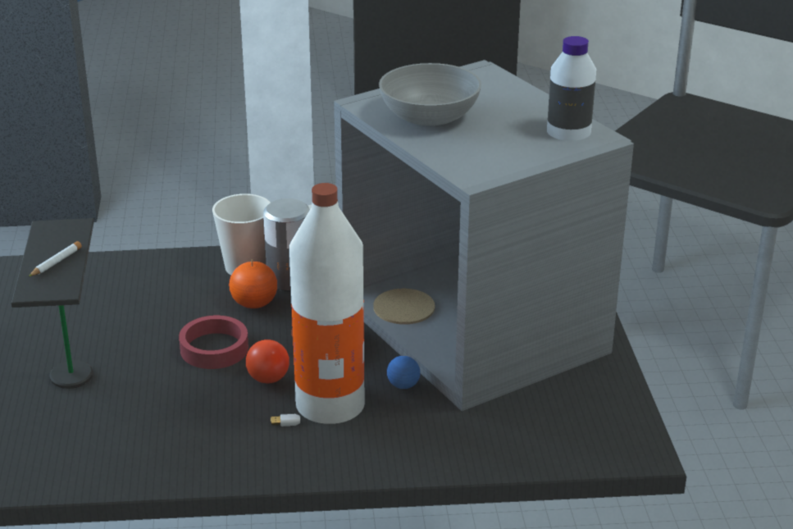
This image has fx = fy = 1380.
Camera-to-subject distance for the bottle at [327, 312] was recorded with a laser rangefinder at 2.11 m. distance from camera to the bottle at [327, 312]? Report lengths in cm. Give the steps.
Depth = 211.0 cm (from the question)
There's nothing to calculate: the depth is 211.0 cm.
